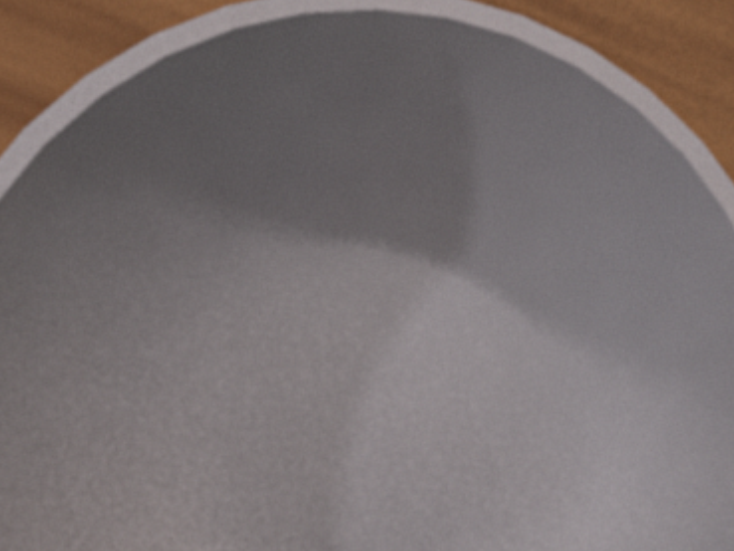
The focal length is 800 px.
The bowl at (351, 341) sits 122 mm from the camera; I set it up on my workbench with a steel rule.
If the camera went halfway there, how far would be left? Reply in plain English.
It works out to 61 mm.
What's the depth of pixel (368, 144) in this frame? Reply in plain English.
In camera coordinates, pixel (368, 144) has a depth of 118 mm.
